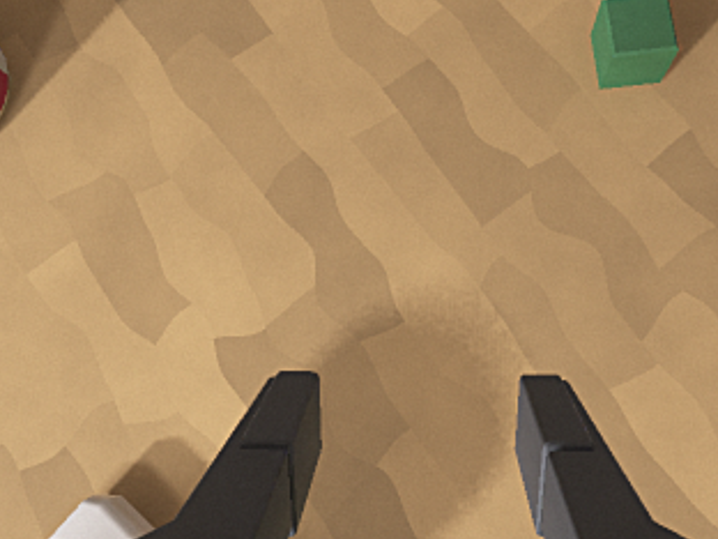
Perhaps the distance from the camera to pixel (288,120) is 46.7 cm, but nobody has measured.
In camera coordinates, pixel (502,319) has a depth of 22.8 cm.
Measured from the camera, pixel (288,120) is 26.3 cm away.
